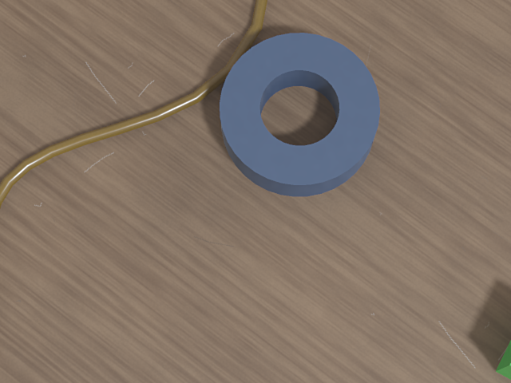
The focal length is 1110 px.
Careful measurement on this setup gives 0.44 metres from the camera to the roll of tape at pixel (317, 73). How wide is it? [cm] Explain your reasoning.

Distance ≈ 44.0 cm (your figure)
Opposite edges: (219, 114), (379, 114)
Size in the image = 379 − 219 = 160 px
True size = distance × size in the image ÷ focal length = 44.0 × 160 ÷ 1110 = 6.3 cm
